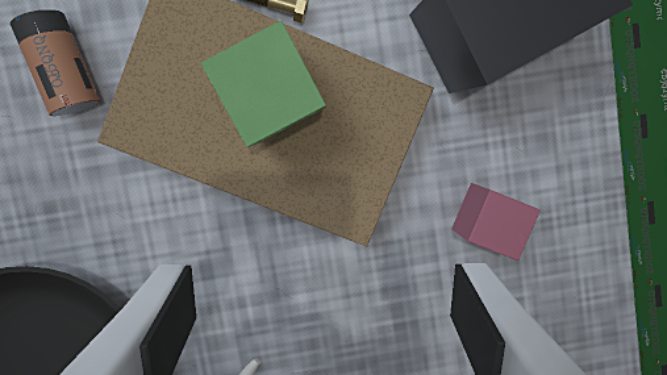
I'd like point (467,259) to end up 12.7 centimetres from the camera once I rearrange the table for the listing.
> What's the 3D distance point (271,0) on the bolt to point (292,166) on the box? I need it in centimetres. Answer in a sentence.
The distance is about 9.2 centimetres.
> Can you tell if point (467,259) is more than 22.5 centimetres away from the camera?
Yep.
